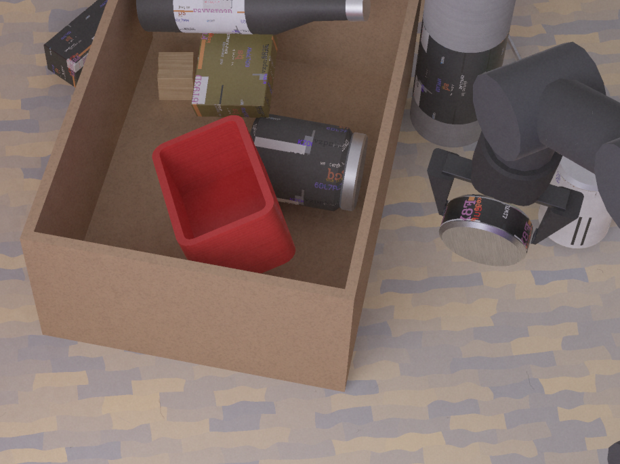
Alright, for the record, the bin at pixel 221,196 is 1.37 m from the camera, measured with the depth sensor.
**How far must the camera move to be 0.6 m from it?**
0.77 m.

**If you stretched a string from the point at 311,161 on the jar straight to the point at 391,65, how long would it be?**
~0.19 m.

